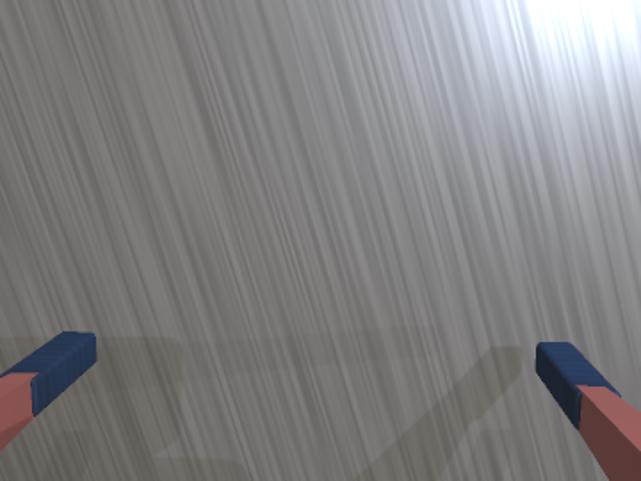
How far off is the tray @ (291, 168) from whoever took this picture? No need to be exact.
0.15 m
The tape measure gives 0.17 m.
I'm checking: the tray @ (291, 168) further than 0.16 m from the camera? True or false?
true
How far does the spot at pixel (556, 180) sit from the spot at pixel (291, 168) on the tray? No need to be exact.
0.08 m
